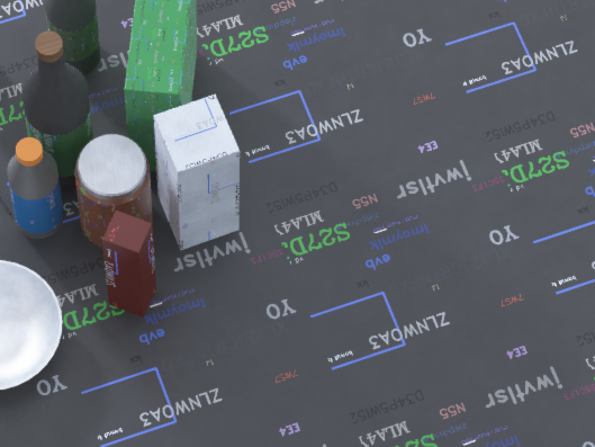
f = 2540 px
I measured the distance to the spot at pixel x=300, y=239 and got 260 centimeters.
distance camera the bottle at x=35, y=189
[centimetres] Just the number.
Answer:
249
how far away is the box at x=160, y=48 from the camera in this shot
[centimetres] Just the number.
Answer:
248
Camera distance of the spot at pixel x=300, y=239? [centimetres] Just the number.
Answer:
260
